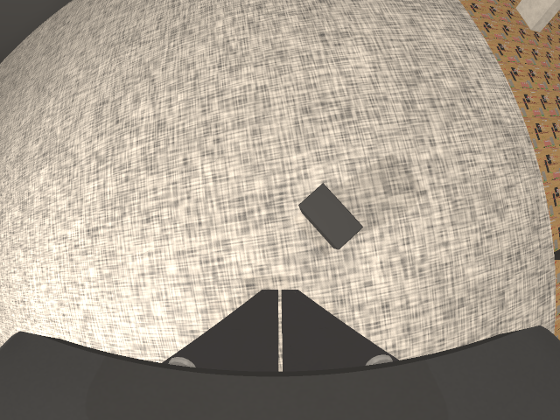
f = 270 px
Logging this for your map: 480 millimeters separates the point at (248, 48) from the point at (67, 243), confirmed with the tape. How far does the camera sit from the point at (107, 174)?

396 millimeters.

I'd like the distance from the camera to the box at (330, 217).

266 millimeters.

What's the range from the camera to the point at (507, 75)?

1223 millimeters.

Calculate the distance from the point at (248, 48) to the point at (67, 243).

480 millimeters.

